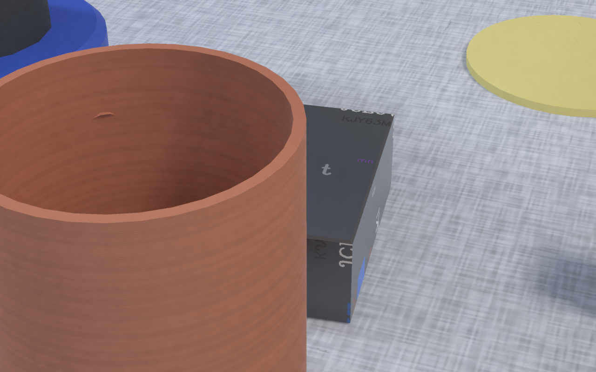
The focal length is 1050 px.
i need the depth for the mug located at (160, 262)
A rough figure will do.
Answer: The mug located at (160, 262) sits about 8in away.
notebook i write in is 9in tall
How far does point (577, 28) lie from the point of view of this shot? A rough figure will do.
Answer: 21in or so.
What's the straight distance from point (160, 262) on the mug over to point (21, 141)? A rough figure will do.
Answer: I'd say 3in.
